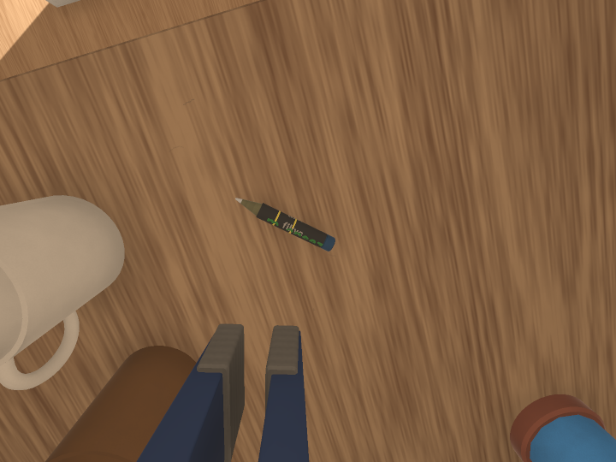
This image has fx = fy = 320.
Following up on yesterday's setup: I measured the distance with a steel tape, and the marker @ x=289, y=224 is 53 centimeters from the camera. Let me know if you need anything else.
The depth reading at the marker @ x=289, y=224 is 53 centimeters.
